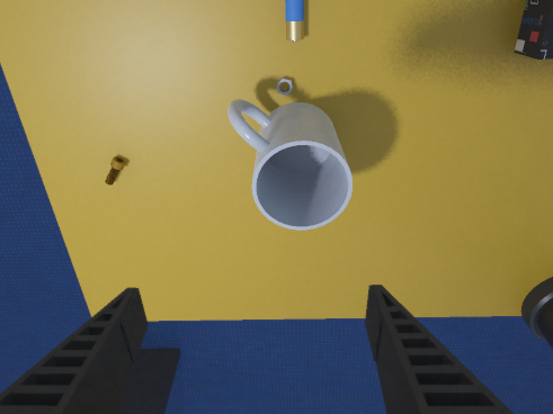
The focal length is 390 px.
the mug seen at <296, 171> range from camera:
37.1cm
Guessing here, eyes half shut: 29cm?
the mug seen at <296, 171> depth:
37.1cm
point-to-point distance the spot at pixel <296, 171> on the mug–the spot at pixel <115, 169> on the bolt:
17.2cm
